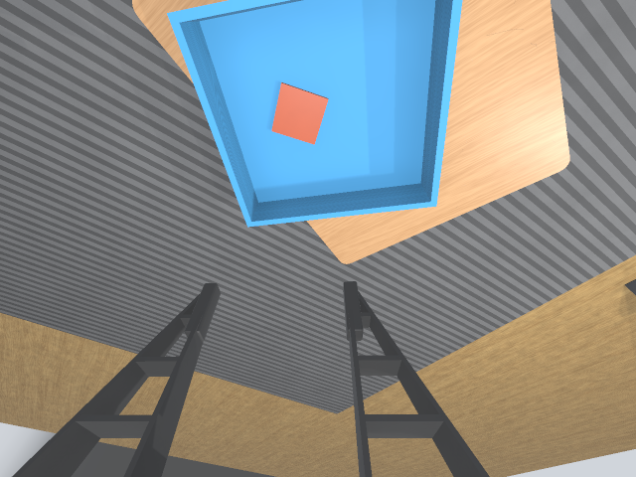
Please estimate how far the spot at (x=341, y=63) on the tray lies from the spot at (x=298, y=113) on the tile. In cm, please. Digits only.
6

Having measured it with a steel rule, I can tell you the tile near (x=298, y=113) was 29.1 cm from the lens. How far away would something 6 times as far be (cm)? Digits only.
174.6

